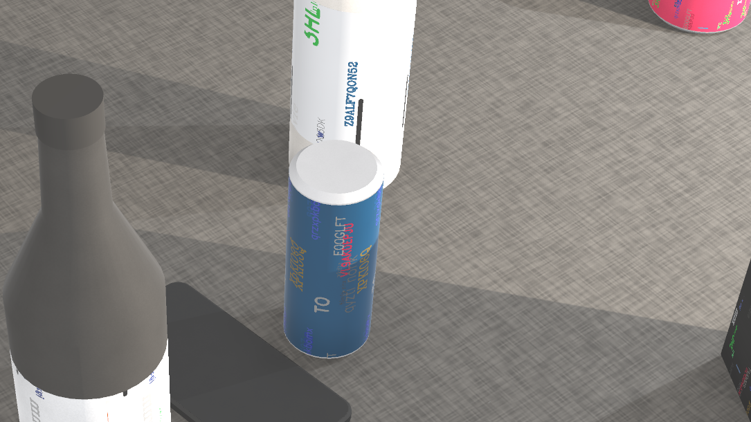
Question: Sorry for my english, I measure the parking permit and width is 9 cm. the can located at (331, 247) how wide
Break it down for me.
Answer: Distance from the camera ≈ 94.5 cm
Endpoints: (285, 246), (377, 251)
Span in the image = √((377 − 285)² + (251 − 246)²) = 92 px
Focal length ≈ 1660 px
Real span = distance from the camera × span in the image / focal length = 94.5 × 92 / 1660 = 5.2 cm
